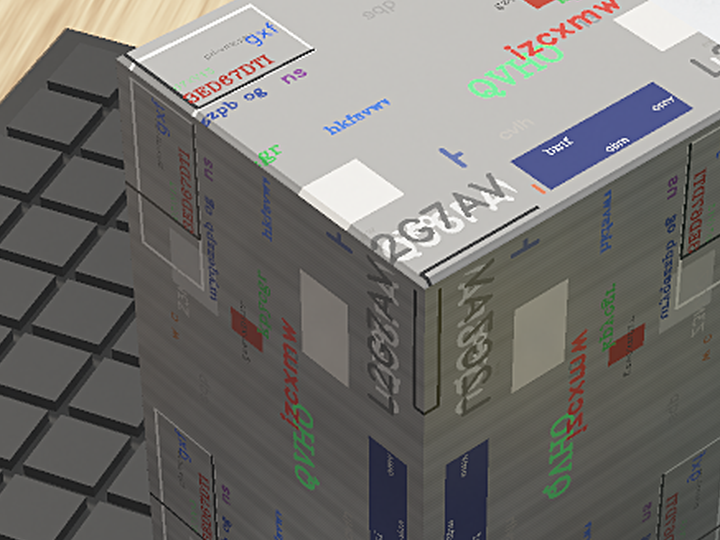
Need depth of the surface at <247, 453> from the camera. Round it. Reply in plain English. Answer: The z-distance from the camera to the surface at <247, 453> is 0.47 m.
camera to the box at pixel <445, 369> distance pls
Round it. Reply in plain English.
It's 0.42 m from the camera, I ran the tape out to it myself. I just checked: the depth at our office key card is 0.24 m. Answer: In camera coordinates, the box at pixel <445, 369> has a depth of 0.42 m.
